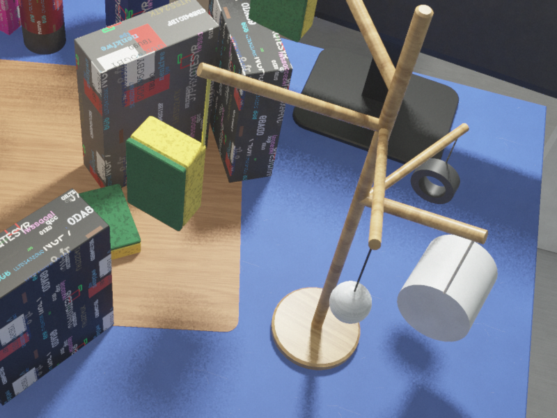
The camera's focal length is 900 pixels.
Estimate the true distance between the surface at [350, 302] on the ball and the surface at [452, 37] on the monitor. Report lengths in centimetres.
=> 60.2 cm
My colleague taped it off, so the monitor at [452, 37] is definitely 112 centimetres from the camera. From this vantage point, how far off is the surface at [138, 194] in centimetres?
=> 79.2 cm
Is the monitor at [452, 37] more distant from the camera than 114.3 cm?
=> No
